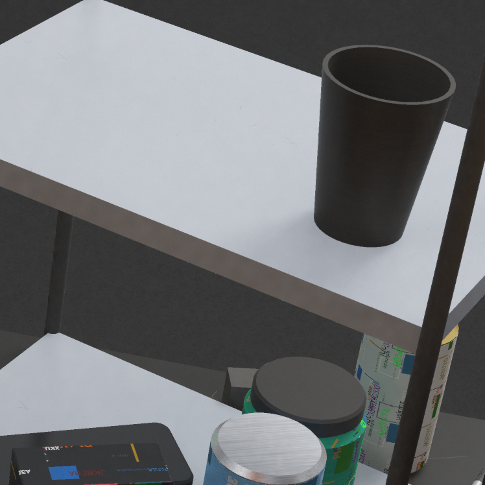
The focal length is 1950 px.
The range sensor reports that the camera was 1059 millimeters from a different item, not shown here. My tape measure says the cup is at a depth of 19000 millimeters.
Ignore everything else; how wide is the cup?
64 millimeters
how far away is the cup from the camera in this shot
It looks closer to 1067 millimeters, so I'd double-check that 19000 millimeters.
